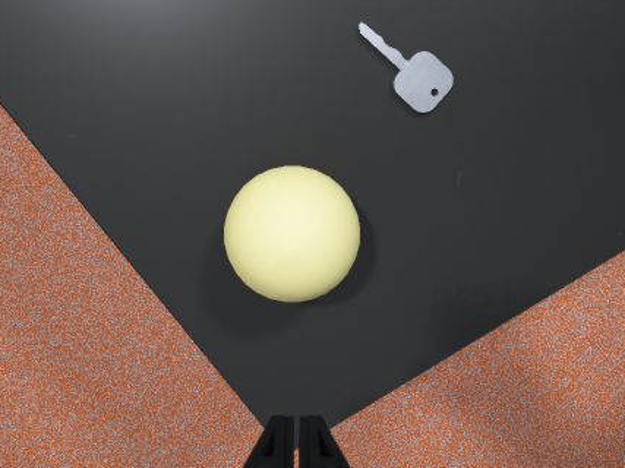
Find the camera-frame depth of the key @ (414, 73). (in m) Approximately 0.281 meters.
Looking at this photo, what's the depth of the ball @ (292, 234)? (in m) Approximately 0.237 meters.
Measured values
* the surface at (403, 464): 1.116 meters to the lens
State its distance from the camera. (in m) 1.116 meters.
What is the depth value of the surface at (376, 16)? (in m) Approximately 0.286 meters.
